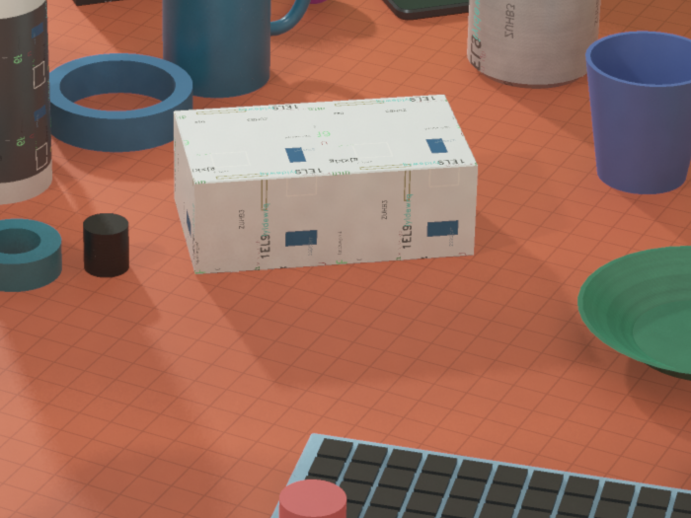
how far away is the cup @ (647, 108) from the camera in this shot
1.87 m
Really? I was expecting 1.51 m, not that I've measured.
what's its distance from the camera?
1.87 m
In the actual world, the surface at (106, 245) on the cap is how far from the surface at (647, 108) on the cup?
0.35 m
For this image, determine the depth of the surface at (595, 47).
1.91 m
